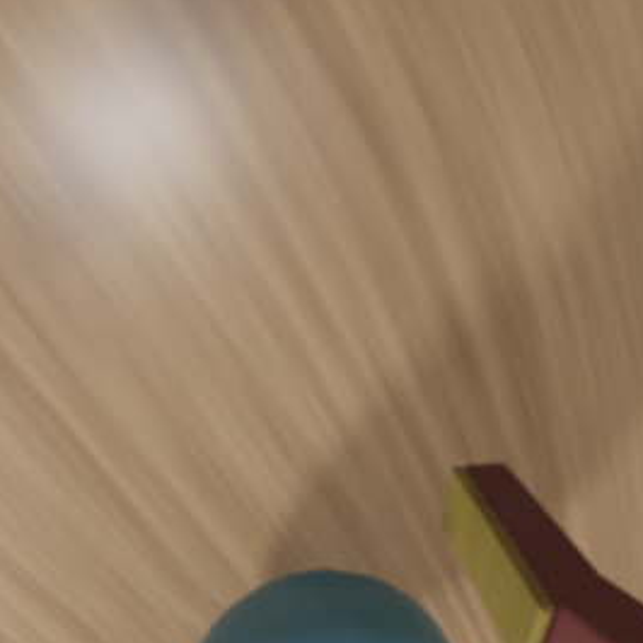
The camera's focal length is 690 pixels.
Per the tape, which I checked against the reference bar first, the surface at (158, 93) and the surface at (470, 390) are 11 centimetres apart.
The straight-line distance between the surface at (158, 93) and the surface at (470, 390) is 11 centimetres.
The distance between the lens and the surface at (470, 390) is 19 centimetres.
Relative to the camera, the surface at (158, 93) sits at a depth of 14 centimetres.
